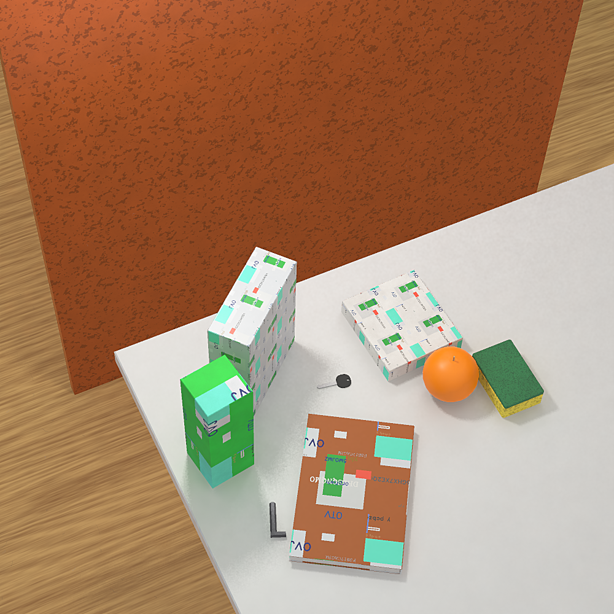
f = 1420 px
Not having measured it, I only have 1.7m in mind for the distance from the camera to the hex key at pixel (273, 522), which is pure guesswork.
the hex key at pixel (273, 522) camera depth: 1.97m
